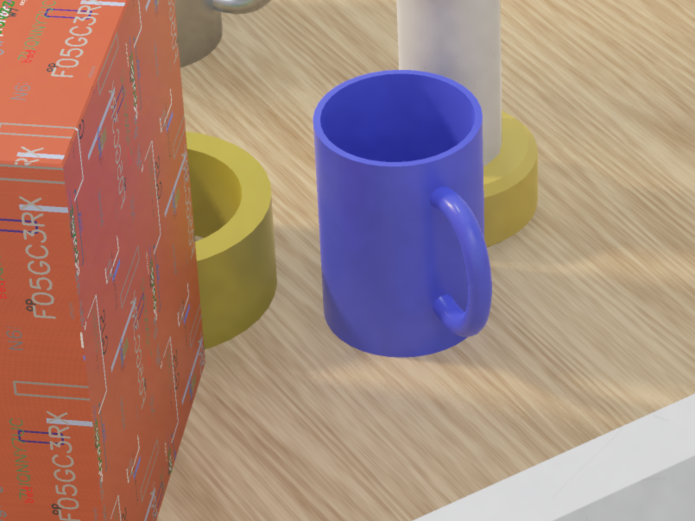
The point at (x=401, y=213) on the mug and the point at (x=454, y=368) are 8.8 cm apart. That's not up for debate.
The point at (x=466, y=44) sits 150 cm from the camera.
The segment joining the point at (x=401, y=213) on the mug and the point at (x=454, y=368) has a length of 8.8 cm.
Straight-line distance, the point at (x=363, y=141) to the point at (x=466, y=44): 6.7 cm.
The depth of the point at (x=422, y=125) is 150.1 cm.
